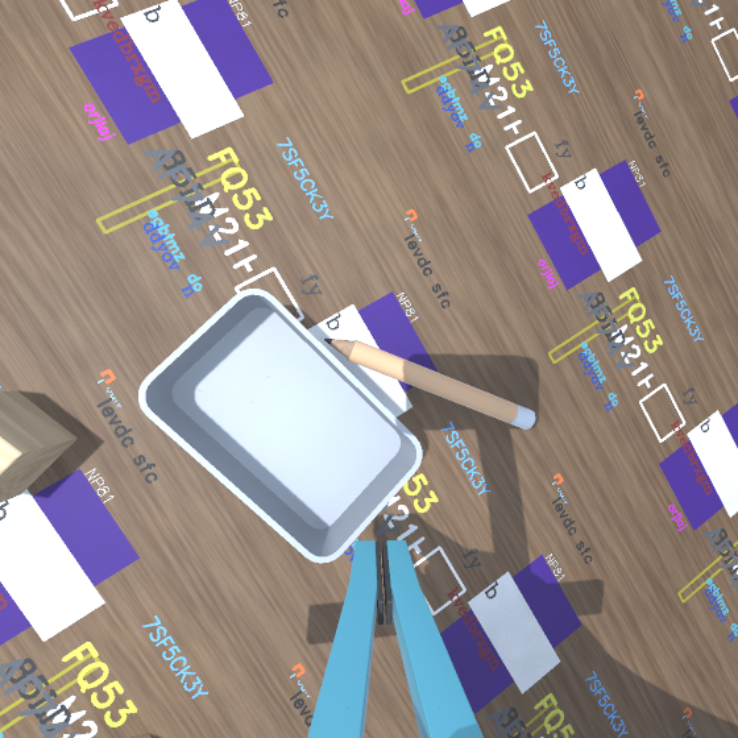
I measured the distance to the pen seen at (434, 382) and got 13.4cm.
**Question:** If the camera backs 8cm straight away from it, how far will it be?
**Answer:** 21.4cm

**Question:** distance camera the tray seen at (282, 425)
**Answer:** 13cm

